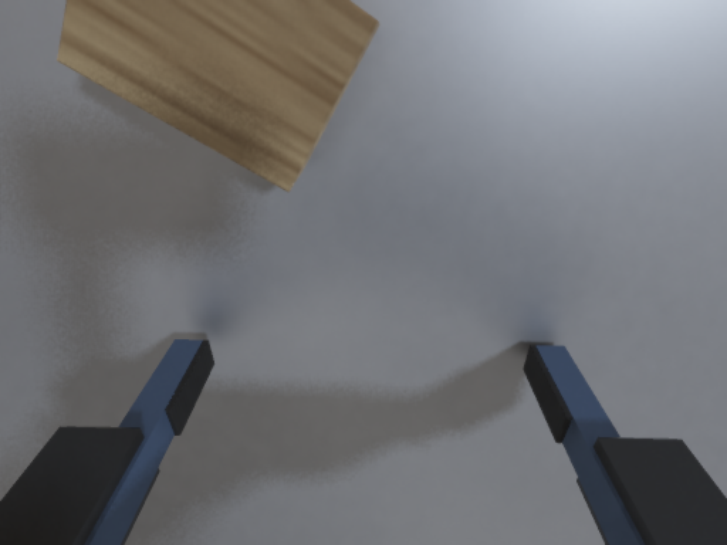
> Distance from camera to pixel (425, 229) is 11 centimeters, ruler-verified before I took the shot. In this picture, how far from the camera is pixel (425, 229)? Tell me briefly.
11 centimeters from the camera.
